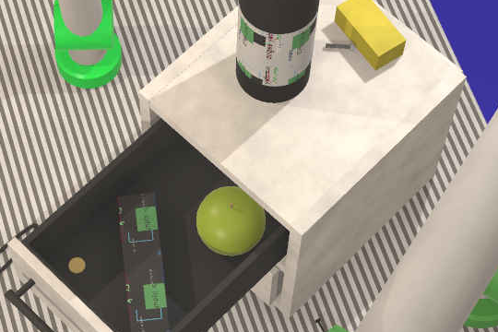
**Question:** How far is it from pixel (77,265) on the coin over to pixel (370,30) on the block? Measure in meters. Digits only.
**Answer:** 0.45

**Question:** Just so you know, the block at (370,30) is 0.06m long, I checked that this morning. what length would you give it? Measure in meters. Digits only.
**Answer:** 0.06

